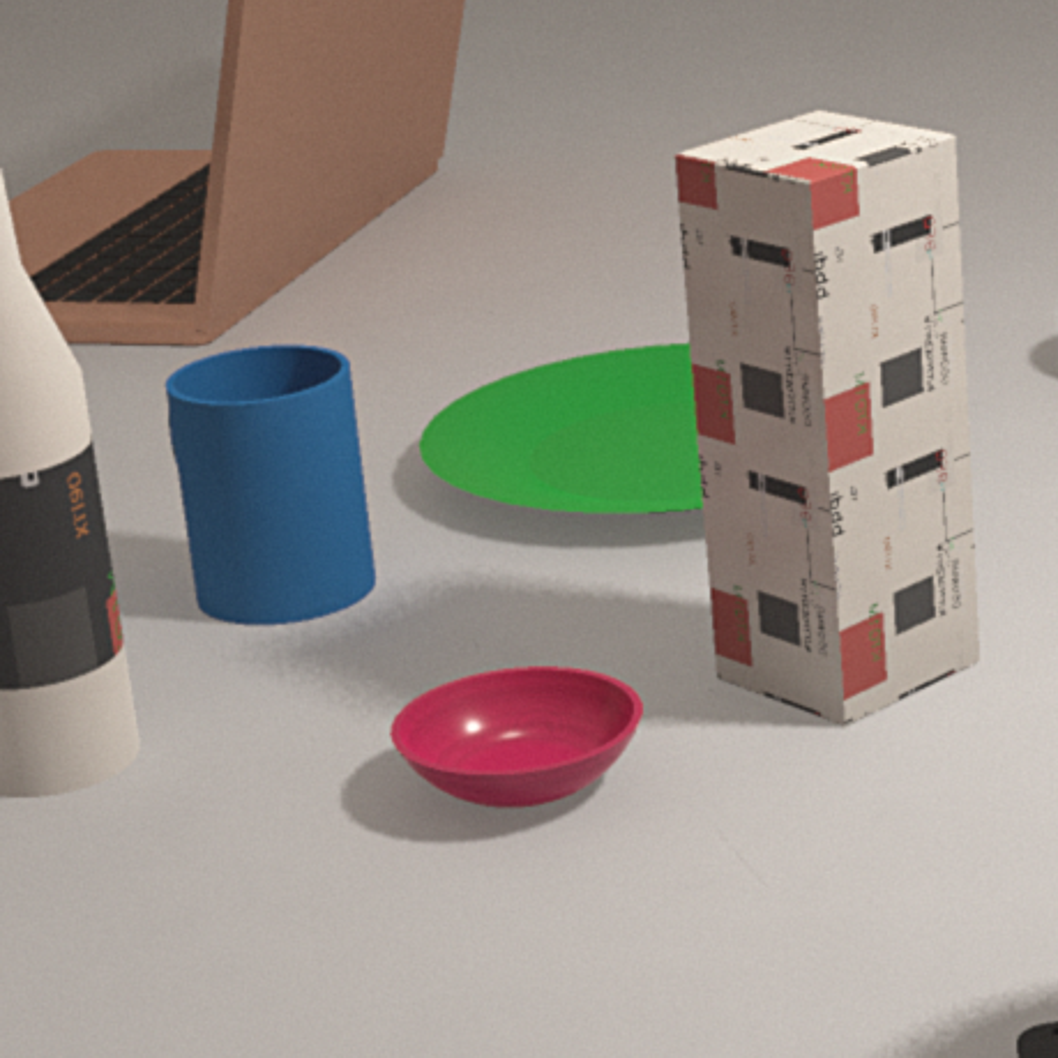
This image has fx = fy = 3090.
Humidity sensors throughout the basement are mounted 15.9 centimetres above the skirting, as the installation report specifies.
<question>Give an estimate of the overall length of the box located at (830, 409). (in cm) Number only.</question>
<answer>20.8</answer>
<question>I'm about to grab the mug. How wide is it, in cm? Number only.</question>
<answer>6.8</answer>
